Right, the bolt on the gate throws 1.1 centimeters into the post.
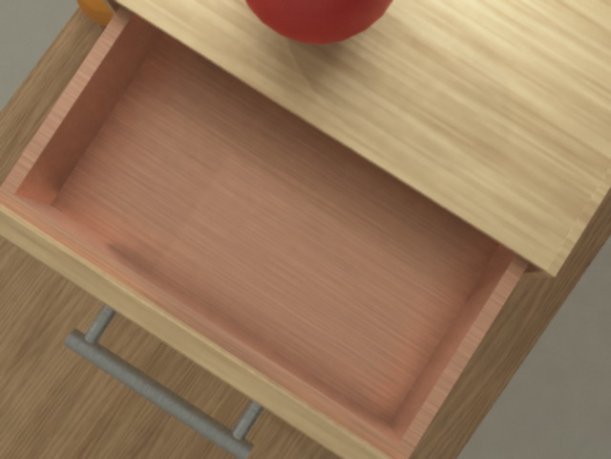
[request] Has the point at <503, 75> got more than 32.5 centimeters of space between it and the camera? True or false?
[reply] True
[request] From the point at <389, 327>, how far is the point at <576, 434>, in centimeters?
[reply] About 136.5 centimeters
